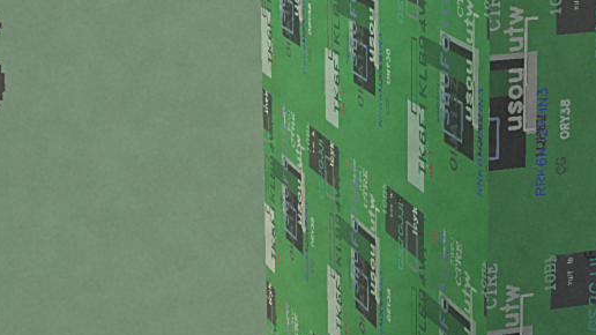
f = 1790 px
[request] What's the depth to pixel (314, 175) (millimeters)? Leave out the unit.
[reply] 426
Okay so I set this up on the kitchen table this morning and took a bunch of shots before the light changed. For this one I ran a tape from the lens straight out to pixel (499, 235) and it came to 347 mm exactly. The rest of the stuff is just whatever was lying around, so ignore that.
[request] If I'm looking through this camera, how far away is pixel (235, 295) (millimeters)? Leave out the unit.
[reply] 228
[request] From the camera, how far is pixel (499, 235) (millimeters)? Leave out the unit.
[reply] 347
